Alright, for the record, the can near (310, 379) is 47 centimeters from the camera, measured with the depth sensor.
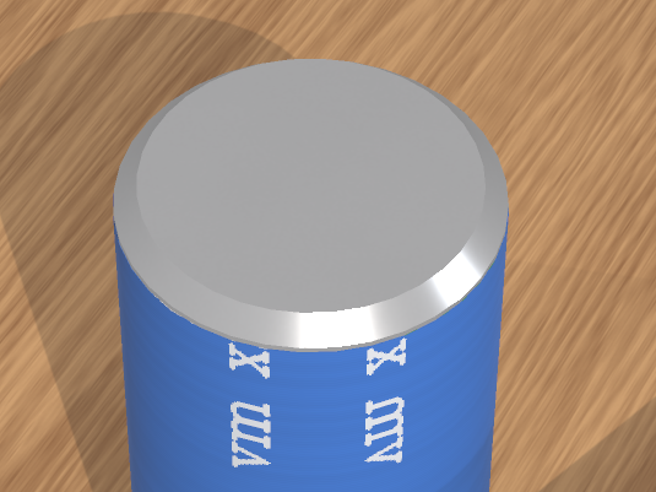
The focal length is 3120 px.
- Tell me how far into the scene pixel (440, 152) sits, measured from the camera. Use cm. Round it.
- 49 centimeters
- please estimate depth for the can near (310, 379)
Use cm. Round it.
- 47 centimeters
